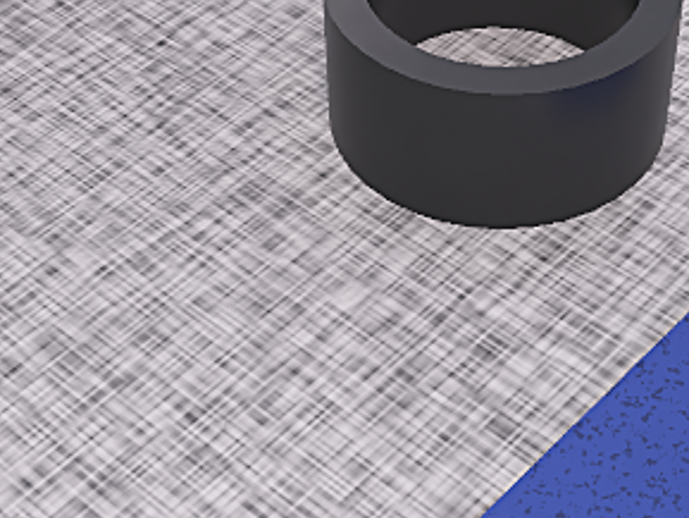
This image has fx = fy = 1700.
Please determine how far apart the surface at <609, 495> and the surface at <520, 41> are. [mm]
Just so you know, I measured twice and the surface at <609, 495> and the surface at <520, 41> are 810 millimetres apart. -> 810 millimetres
